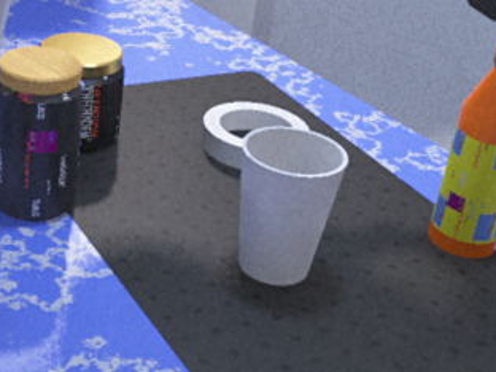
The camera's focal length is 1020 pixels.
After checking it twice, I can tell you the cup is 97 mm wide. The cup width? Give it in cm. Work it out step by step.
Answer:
True size ≈ 9.7 cm (given)
No estimate is needed, so the answer is 9.7 cm.
